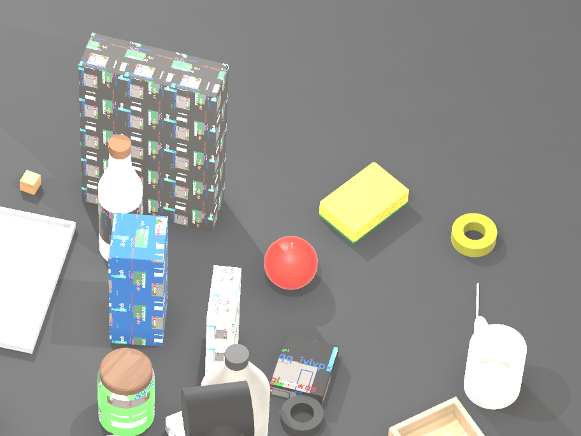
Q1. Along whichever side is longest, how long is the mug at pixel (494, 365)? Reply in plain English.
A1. Roughly 12 cm.

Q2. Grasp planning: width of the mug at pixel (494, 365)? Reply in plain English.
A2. Somewhere near 8 cm.

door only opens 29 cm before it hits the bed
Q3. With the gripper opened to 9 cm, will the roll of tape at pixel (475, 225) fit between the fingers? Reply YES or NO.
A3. YES

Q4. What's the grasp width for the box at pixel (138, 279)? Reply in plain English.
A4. 8 cm or so.

